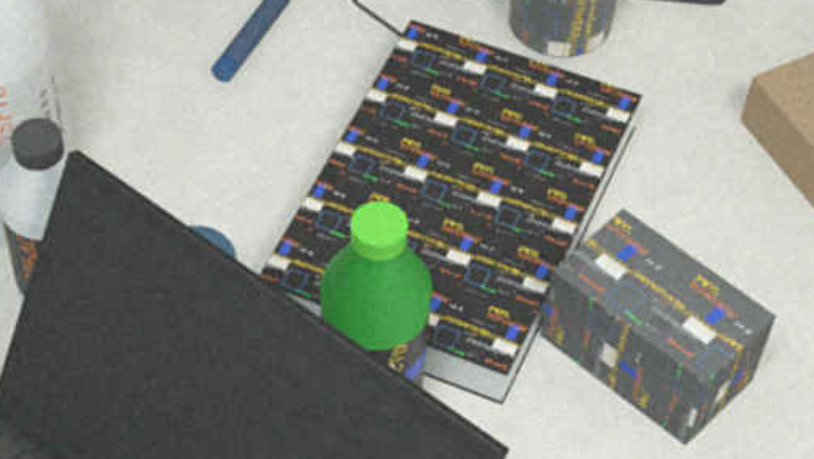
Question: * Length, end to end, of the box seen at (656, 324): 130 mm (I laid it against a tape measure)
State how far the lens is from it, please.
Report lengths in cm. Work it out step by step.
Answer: True span ≈ 13.0 cm (from the question)
Edges: (567, 257), (742, 389)
Span in pixels = √((742 - 567)² + (389 - 257)²) = 219 px
Focal length ≈ 1810 px
Depth = focal length · true span / span in pixels = 1810 · 13.0 / 219 = 107.4 cm
